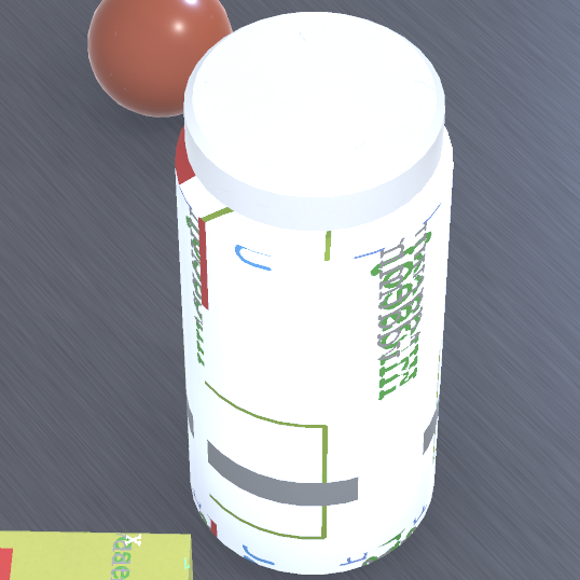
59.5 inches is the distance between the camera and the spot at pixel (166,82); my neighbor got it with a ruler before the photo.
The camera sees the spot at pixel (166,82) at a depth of 59.5 inches.
